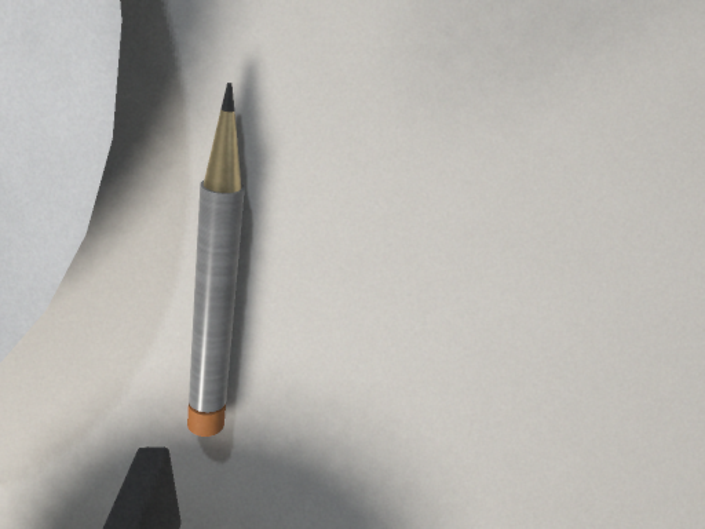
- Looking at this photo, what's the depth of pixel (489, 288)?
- About 5.9 inches from the camera.
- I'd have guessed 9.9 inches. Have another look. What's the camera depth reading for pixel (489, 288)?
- Depth: 5.9 inches.
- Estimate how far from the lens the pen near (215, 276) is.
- The depth is 5.5 inches.
